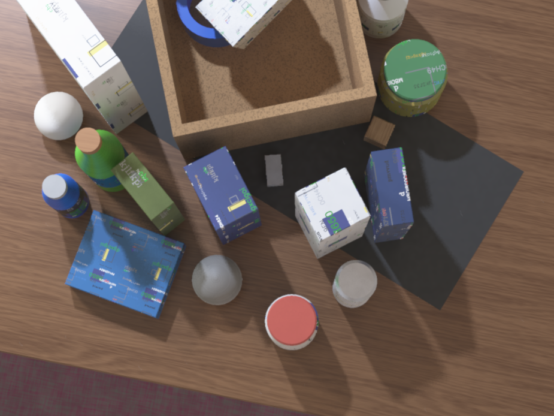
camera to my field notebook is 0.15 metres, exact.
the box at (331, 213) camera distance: 1.6 metres.
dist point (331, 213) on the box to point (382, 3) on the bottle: 0.3 metres.
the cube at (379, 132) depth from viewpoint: 1.8 metres.
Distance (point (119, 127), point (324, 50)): 0.3 metres.
